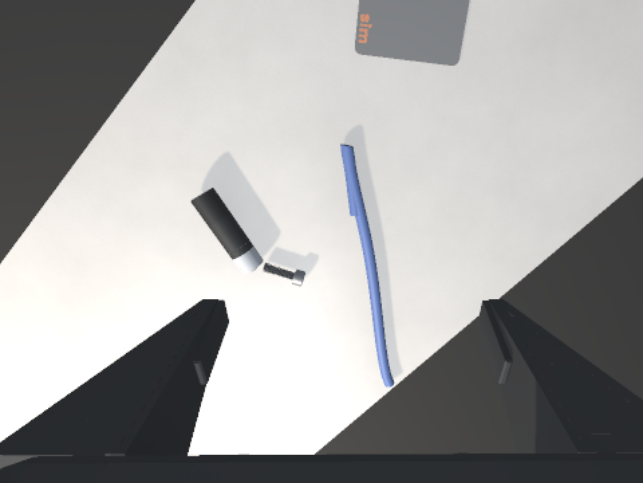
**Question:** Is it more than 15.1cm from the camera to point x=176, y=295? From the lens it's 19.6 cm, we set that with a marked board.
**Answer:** yes

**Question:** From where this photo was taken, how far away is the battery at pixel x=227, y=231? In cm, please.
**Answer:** 17.2cm

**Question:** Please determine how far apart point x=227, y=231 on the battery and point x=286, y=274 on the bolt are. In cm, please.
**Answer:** 3.1cm

